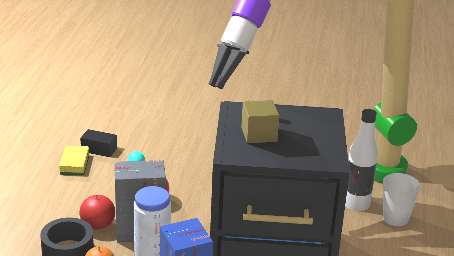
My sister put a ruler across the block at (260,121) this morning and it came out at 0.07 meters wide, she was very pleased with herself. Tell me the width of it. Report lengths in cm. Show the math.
Physical span = 7.0 cm (given)
Answer: 7.0 cm
